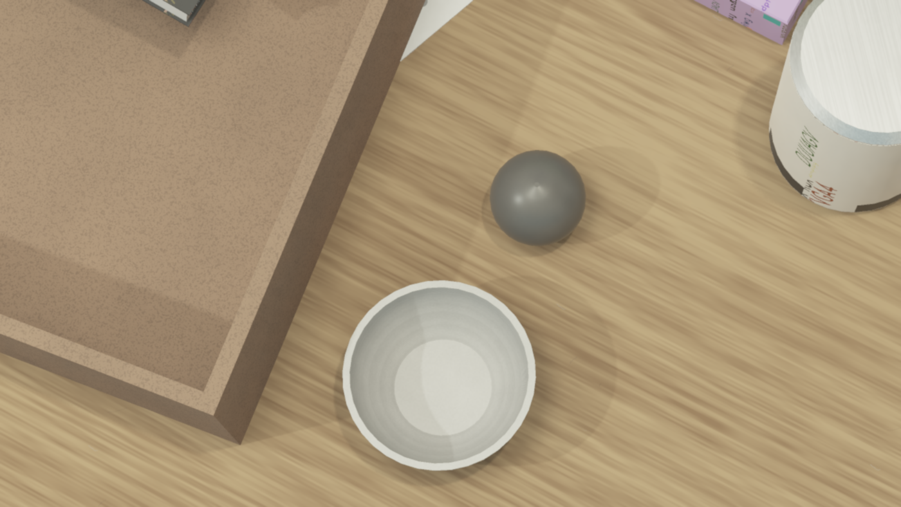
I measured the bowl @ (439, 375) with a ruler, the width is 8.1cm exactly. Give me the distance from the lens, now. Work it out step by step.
Physical size = 8.1 cm (from the question)
Edge pixels: (353, 332), (524, 418)
Apparent size = √((524 - 353)² + (418 - 332)²) = 191 px
Focal length ≈ 2190 px
Distance from the camera = focal length × physical size / apparent size = 2190 × 8.1 / 191 = 92.9 cm
